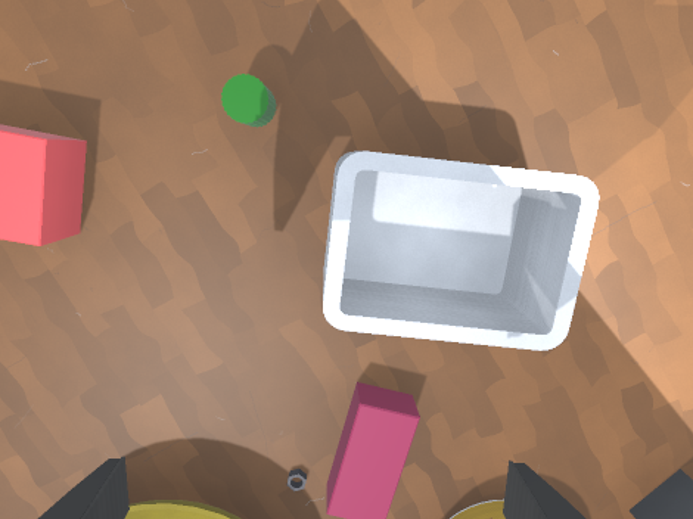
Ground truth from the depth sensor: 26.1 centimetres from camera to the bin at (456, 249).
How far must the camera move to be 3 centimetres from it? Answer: It works out to 23.1 centimetres.
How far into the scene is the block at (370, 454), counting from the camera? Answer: That's 26.1 centimetres.
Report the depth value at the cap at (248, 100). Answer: 21.1 centimetres.
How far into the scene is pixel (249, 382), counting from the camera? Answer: The depth is 27.7 centimetres.
